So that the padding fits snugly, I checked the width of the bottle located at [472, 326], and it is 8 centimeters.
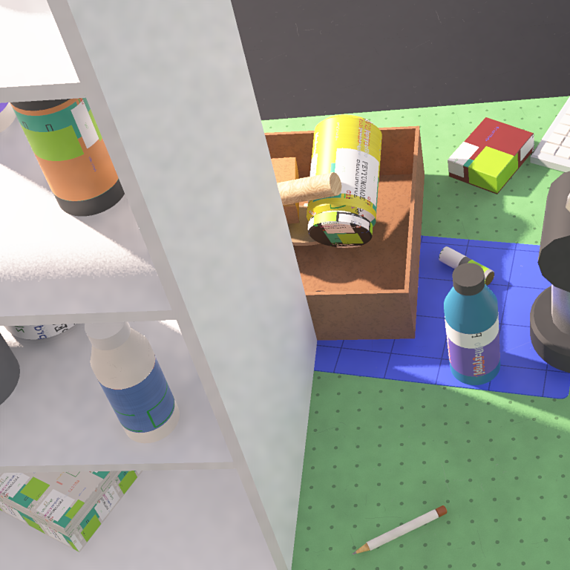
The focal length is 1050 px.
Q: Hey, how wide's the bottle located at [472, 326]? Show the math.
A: Physical span = 8.0 cm (from the question)
Answer: 8.0 cm
